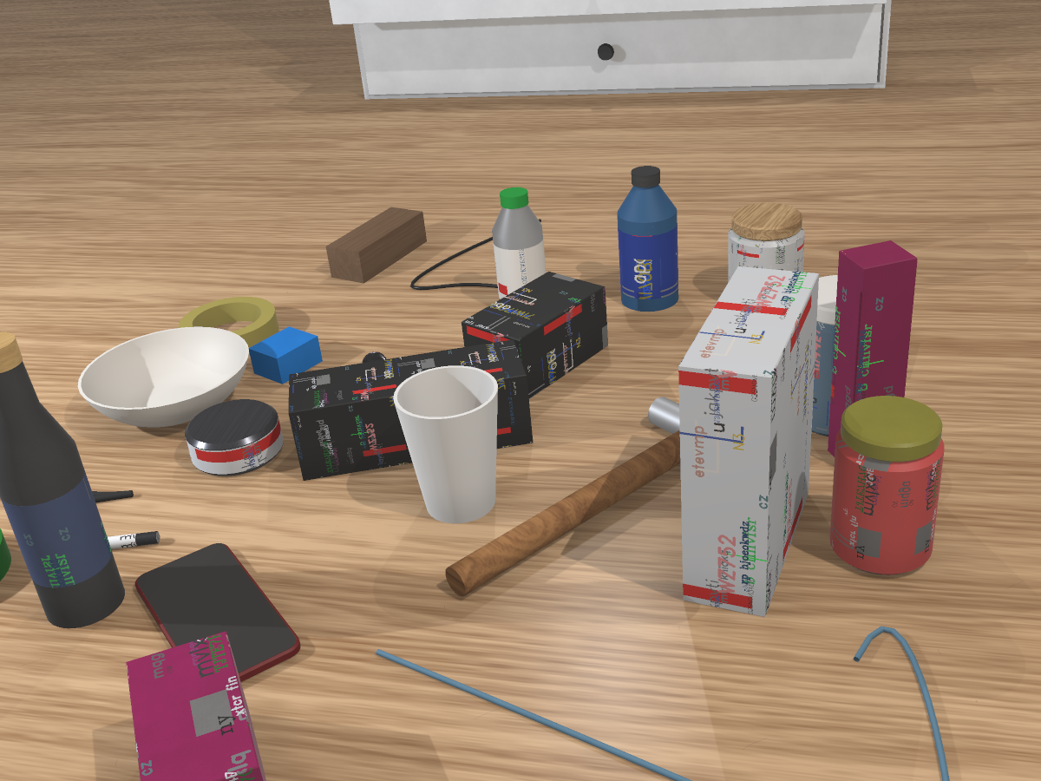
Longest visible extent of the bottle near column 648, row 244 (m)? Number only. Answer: 0.155
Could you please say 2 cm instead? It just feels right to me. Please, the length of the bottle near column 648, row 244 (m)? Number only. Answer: 0.155
